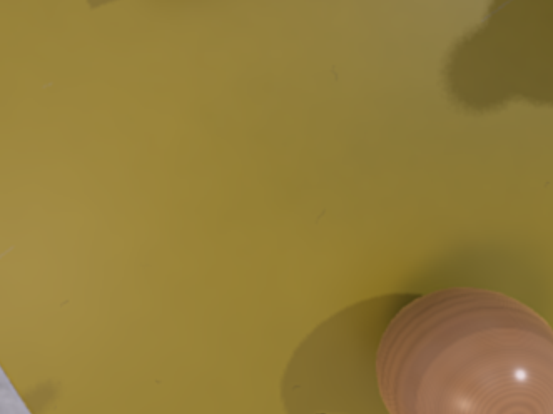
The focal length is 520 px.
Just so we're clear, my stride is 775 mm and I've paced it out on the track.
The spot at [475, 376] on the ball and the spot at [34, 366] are 182 mm apart.
